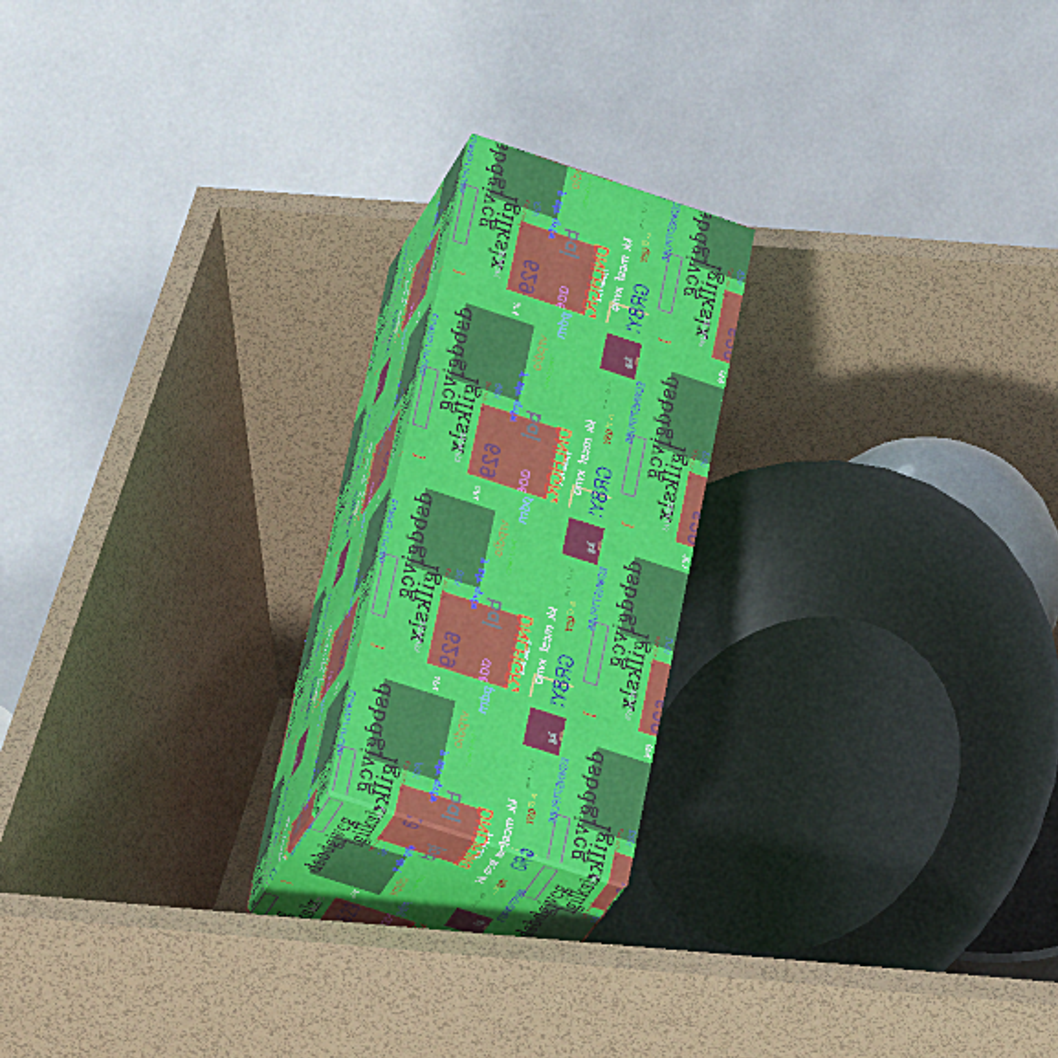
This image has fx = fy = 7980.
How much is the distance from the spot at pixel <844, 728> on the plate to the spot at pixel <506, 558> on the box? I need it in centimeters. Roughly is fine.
11 centimeters
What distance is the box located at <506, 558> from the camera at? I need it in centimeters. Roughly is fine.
182 centimeters
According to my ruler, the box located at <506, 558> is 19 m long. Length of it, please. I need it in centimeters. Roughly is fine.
That 19 m doesn't fit this picture. I'd estimate 19 centimeters.
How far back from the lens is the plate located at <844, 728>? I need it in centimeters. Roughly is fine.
189 centimeters
